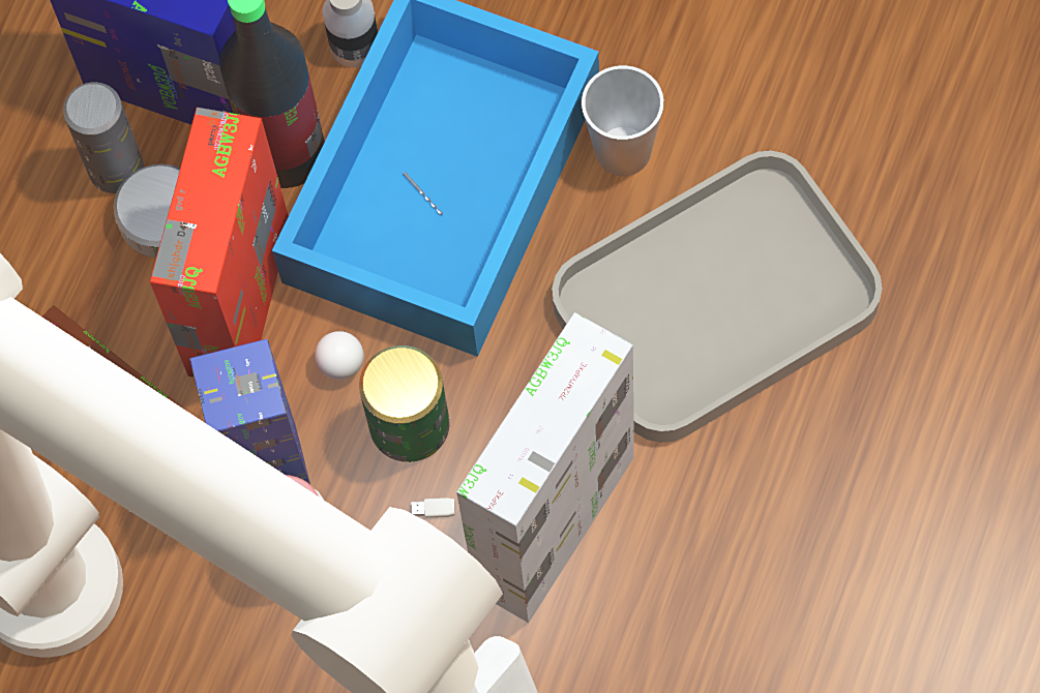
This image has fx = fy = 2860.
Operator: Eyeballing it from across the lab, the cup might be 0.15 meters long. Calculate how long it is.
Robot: Around 0.11 meters long.
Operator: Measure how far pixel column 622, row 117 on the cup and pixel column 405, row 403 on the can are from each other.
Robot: They're about 0.39 meters apart.
